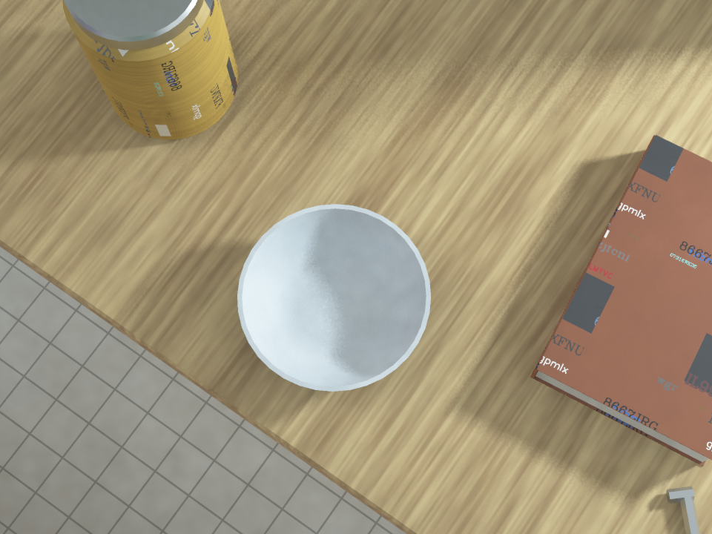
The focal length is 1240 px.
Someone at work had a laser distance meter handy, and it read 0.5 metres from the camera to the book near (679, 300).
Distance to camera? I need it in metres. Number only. 0.5
